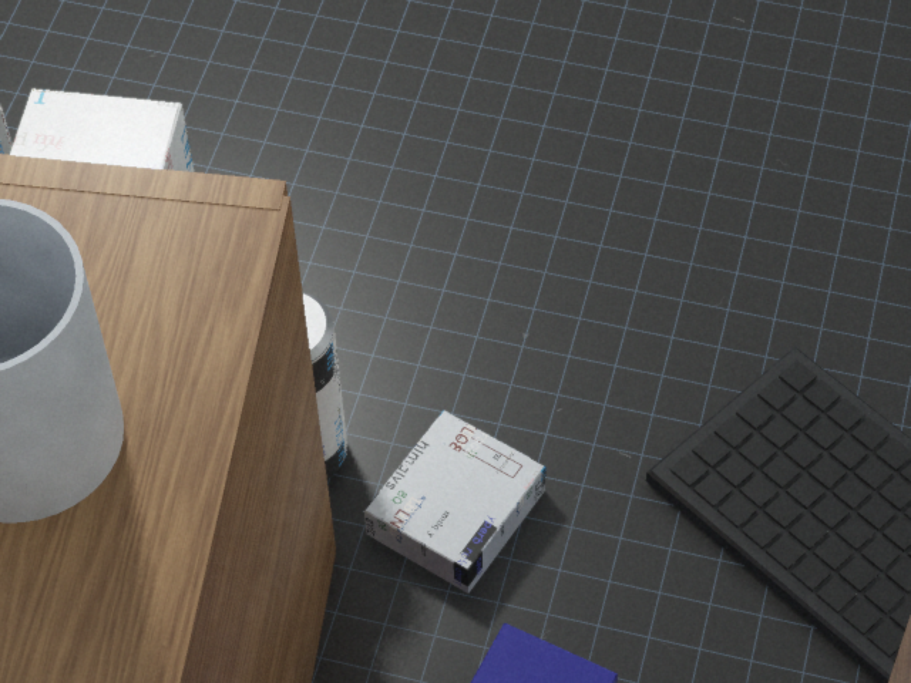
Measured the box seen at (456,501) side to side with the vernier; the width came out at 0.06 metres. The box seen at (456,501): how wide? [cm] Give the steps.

Physical size ~ 6.0 cm (from the question)
No estimate is needed, so the answer is 6.0 cm.
